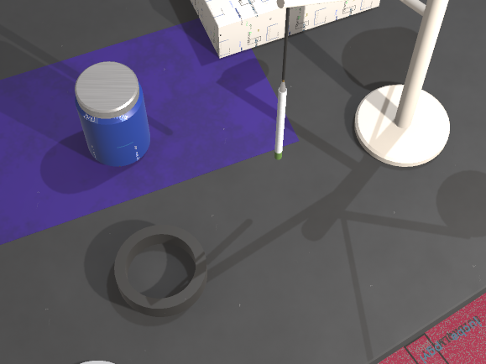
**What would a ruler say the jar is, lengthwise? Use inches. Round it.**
5 inches, roughly.

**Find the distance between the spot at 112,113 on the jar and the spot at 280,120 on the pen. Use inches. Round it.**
7 inches or so.

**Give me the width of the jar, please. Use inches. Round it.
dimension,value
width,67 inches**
About 3 inches, going by the photo. Is 67 inches a typo?

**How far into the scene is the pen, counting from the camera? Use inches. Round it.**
About 33 inches.

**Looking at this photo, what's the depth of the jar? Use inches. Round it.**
I'd say 36 inches.

